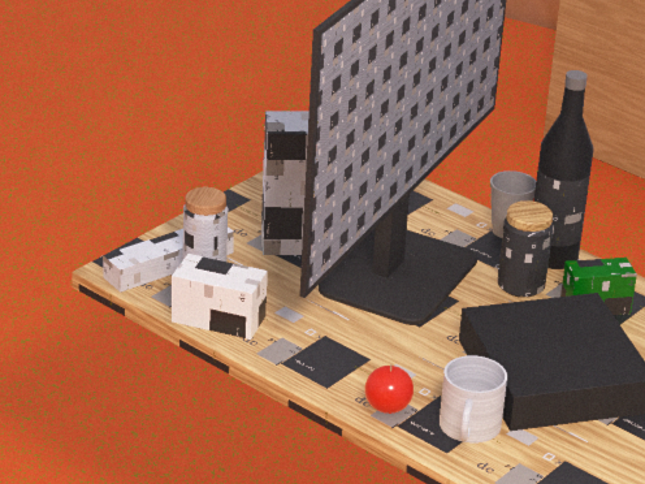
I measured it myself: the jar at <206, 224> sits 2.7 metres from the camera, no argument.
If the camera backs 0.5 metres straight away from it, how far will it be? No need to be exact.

3.2 metres.

